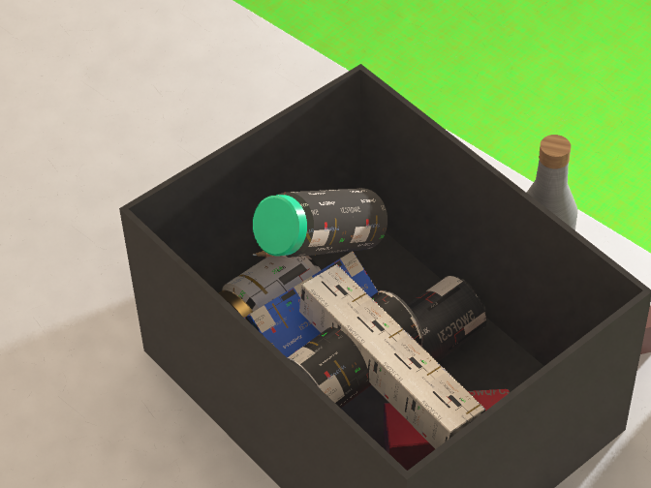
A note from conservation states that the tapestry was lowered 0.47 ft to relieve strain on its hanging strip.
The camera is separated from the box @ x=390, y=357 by 5 ft.
